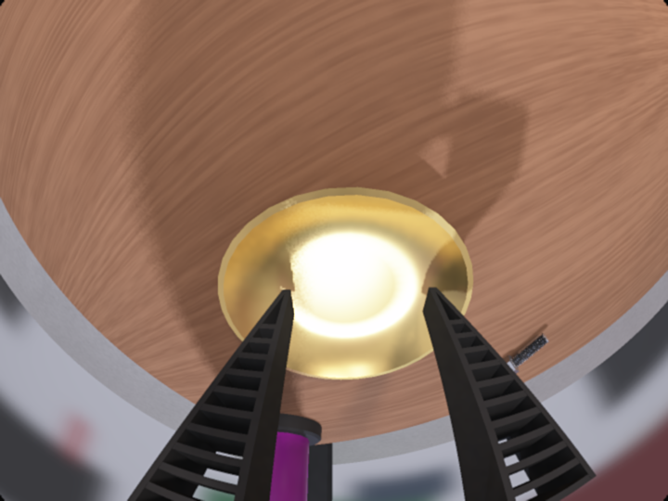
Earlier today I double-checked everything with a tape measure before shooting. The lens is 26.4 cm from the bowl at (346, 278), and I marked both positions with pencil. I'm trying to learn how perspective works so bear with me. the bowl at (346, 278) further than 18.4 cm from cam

yes

